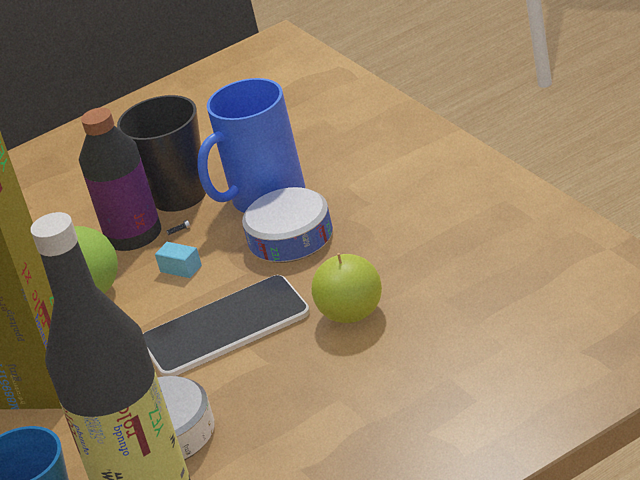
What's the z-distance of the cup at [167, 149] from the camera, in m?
1.7 m
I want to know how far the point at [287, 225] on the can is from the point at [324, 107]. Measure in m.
0.27 m
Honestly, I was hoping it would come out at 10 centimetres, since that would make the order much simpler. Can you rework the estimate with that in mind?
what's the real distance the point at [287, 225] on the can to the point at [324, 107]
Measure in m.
0.27 m
